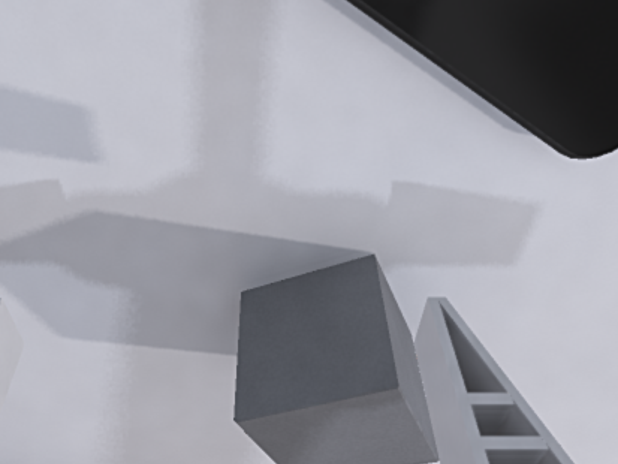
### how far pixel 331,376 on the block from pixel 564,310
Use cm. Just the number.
8.7

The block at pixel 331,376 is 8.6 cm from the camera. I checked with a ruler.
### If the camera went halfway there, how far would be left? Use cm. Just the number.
4.3

